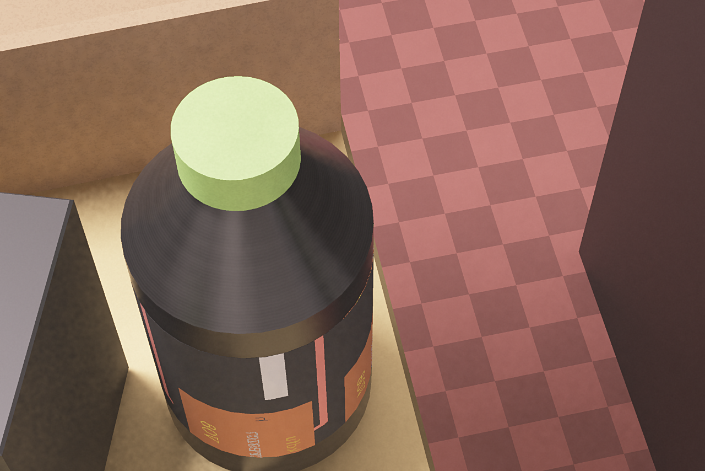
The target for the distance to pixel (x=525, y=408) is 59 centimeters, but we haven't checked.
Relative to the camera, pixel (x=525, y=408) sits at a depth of 139.7 centimeters.
